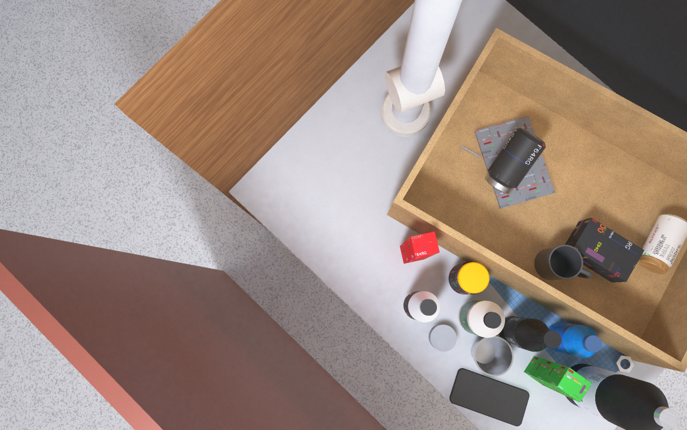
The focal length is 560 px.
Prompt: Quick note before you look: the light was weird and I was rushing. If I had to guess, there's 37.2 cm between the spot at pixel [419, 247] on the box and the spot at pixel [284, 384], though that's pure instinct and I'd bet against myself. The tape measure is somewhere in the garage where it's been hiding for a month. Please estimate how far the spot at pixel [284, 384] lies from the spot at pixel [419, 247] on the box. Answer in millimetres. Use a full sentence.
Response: As the crow flies, the spot at pixel [419, 247] on the box to the spot at pixel [284, 384] is 449 mm.

